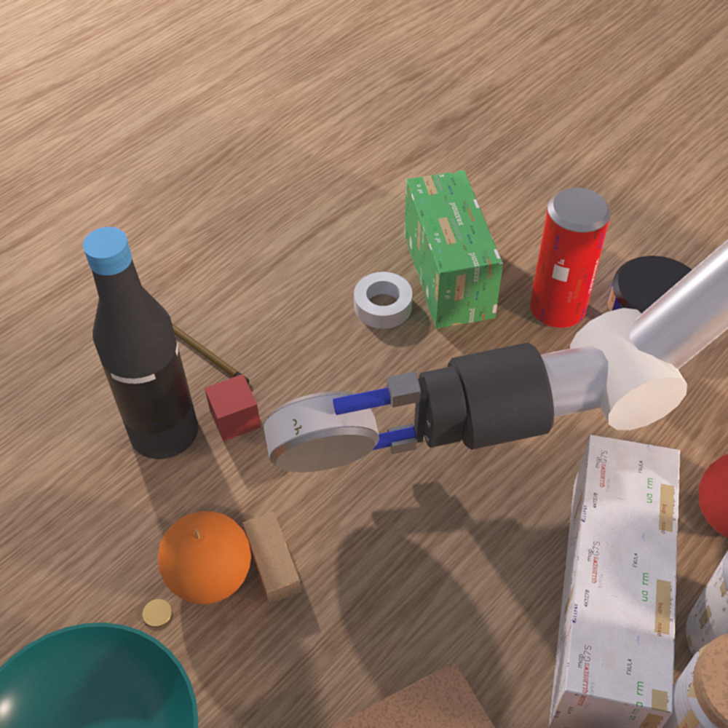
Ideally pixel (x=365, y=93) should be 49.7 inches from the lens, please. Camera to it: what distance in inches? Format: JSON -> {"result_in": 44.8}
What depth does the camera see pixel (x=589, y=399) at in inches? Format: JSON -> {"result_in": 29.4}
